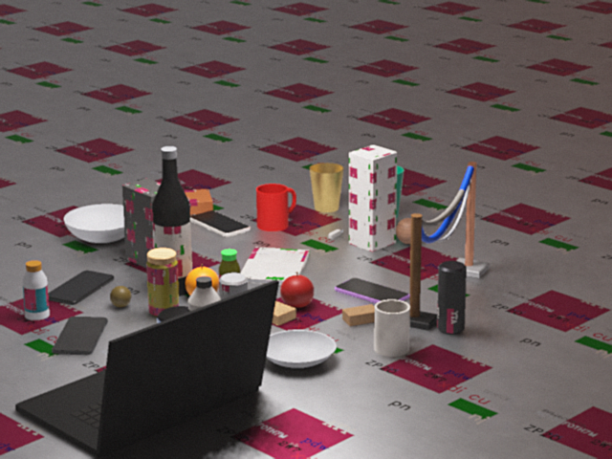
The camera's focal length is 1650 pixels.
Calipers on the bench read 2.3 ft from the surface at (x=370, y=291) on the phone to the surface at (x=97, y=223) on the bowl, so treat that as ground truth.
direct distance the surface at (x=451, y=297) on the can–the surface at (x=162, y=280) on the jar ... 1.8 ft
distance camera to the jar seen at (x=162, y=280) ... 10.3 ft
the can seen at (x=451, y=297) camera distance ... 10.1 ft
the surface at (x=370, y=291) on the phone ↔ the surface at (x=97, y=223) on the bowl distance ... 2.3 ft
